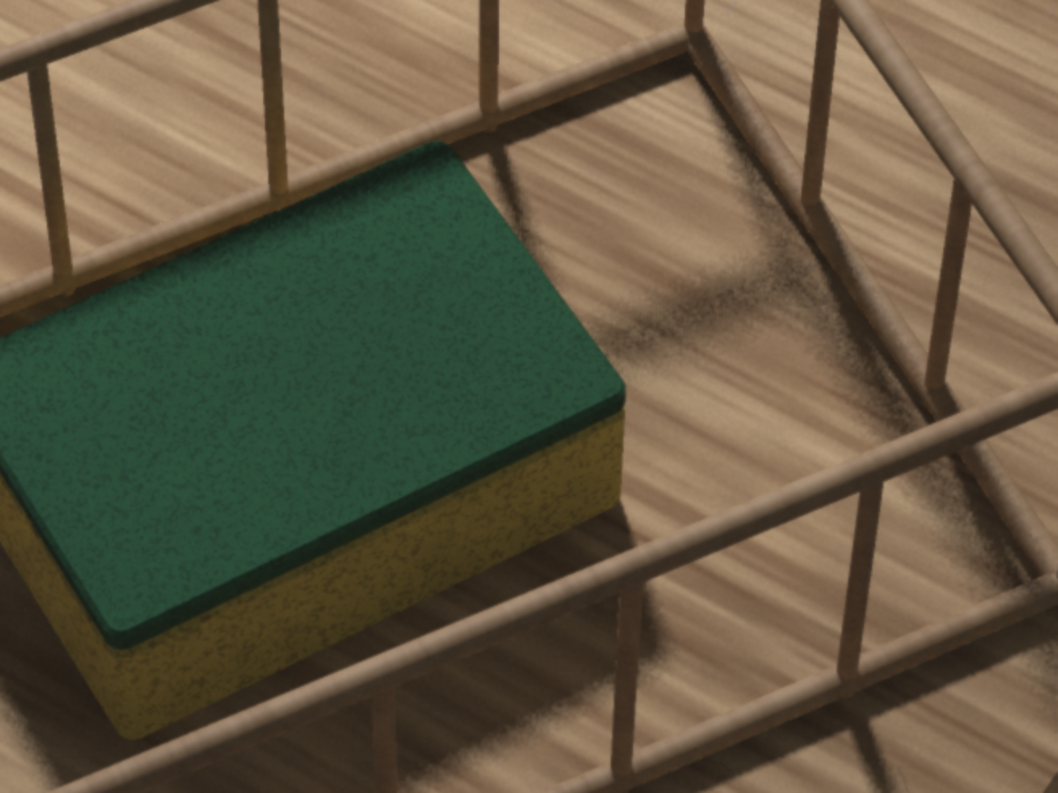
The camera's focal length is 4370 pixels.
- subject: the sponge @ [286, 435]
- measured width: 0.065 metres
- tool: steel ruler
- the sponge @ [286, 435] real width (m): 0.065
